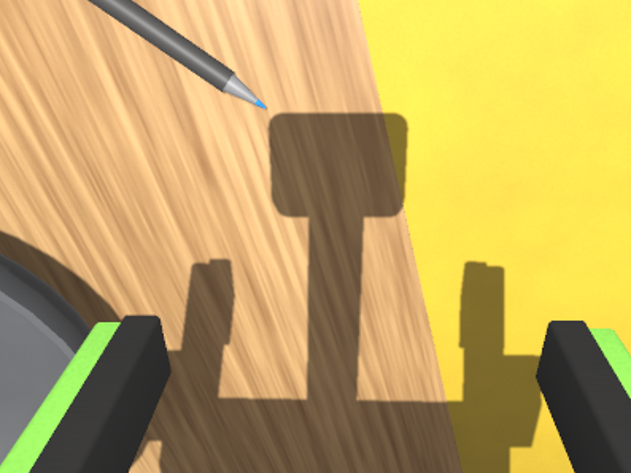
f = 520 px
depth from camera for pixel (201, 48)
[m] ~0.165 m
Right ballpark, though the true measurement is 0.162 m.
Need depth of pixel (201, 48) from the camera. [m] 0.162 m
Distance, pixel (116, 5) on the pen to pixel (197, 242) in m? ~0.082 m
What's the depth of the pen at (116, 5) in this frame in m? ~0.151 m
